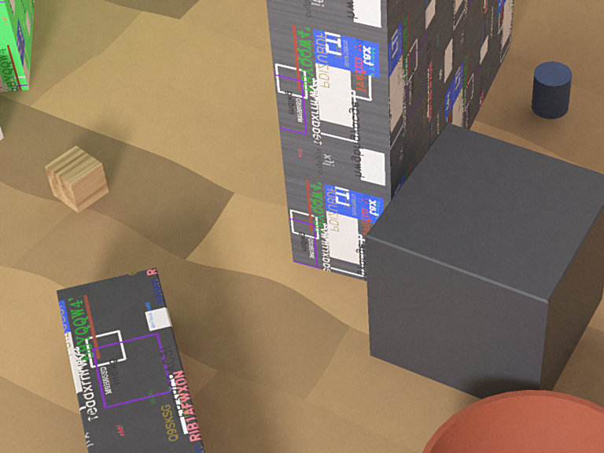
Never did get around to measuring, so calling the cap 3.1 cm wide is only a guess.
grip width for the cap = 2 cm
